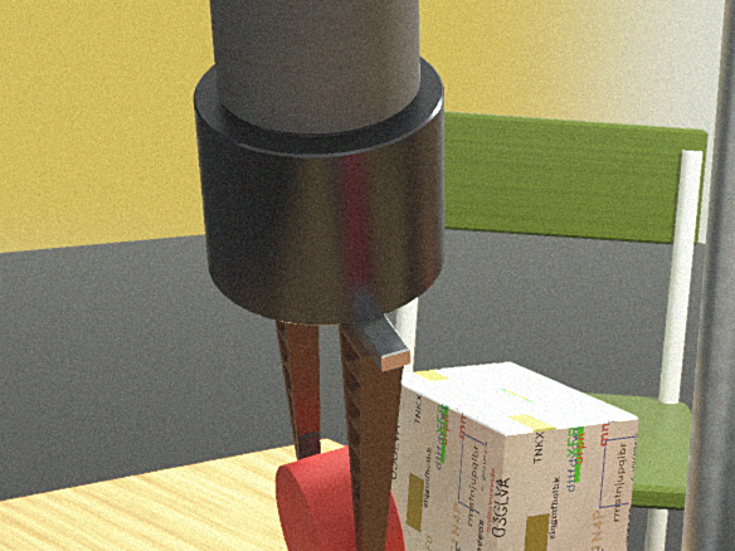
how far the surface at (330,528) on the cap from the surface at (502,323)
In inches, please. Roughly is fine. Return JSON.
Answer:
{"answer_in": 176}
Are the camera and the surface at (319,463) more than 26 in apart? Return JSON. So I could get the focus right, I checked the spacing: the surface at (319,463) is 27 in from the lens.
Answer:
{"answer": true}
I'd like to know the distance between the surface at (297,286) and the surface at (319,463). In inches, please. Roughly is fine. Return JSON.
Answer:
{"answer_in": 5}
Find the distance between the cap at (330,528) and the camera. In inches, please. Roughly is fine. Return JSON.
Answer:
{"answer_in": 26}
